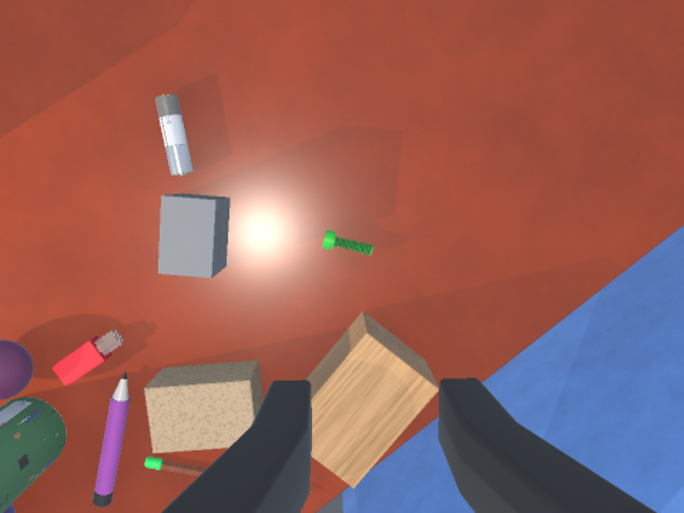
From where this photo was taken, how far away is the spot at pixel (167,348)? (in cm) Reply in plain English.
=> The camera is separated from the spot at pixel (167,348) by 38.6 cm.
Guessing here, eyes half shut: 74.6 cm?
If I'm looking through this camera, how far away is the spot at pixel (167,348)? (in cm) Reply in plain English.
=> The depth at the spot at pixel (167,348) is 38.6 cm.
